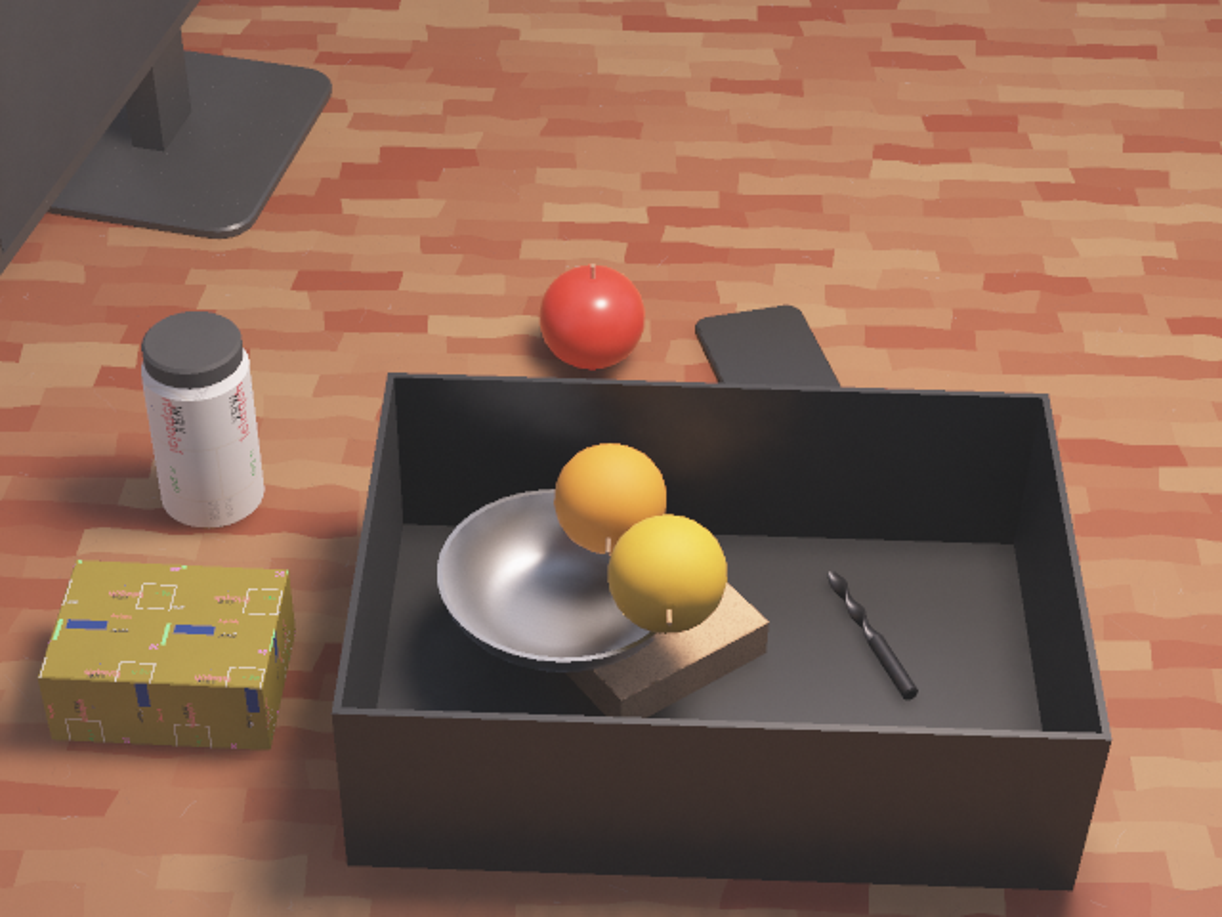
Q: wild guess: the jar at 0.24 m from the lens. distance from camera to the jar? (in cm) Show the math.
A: Physical size ≈ 13.3 cm
Opposite edges: (188, 311), (214, 526)
Apparent size = √((214 − 188)² + (526 − 311)²) = 217 px
Focal length ≈ 2200 px
Distance from the camera = focal length × physical size ÷ apparent size = 2200 × 13.3 ÷ 217 = 134.8 cm
